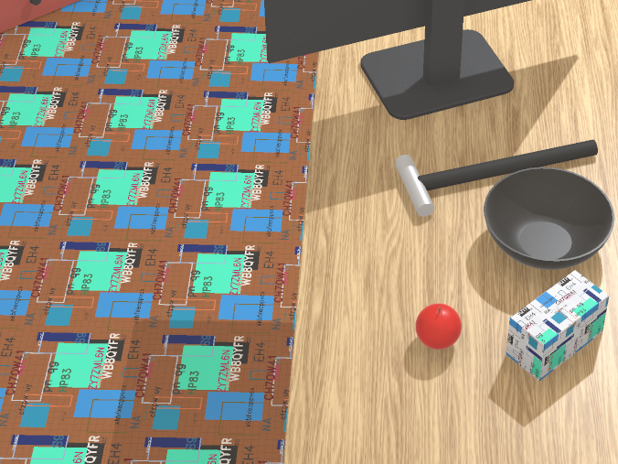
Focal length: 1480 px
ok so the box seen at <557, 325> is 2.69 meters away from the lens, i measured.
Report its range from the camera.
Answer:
2.69 meters
